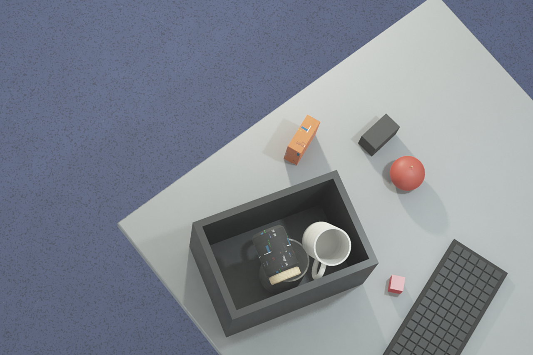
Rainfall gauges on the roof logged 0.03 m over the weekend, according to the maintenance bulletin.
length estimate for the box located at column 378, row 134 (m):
0.08
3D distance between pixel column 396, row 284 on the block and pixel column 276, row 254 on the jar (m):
0.31
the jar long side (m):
0.1
